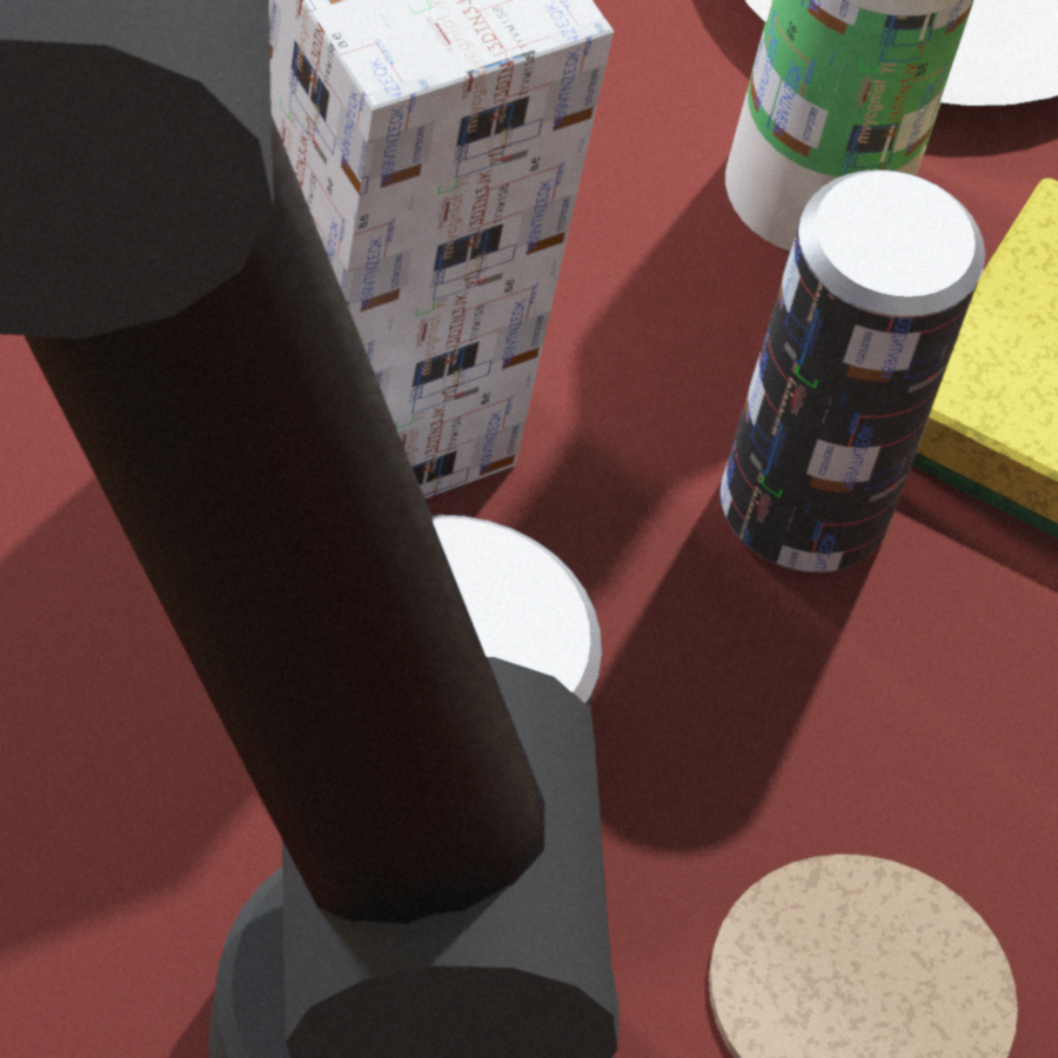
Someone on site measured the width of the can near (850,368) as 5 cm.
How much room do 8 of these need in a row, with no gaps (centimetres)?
40 centimetres.
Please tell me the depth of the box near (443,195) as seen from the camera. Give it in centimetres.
Roughly 101.4 centimetres.
